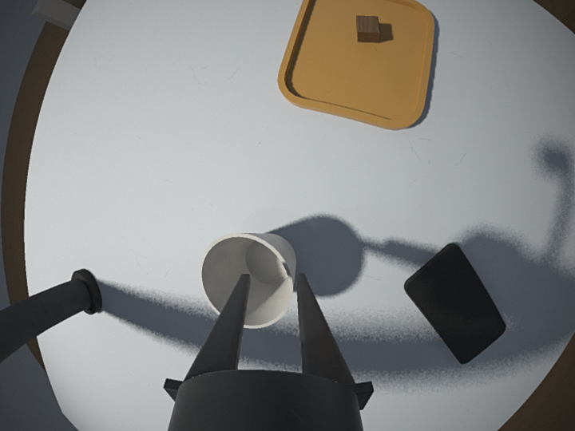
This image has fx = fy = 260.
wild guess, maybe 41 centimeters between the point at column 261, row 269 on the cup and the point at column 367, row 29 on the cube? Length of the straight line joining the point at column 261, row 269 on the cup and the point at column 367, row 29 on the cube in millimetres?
284 millimeters.
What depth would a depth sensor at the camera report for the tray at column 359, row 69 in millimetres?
232 millimeters.
